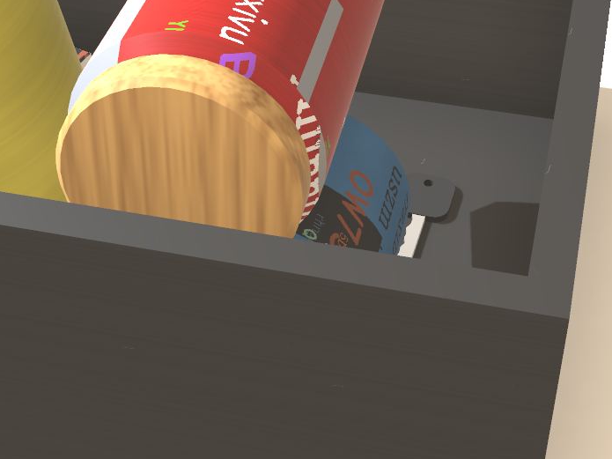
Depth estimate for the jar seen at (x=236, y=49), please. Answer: 35.4 cm.
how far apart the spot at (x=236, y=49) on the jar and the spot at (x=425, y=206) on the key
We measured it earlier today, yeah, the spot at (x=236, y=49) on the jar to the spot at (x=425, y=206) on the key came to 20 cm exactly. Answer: 20 cm.
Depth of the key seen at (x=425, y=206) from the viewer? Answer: 53 cm.
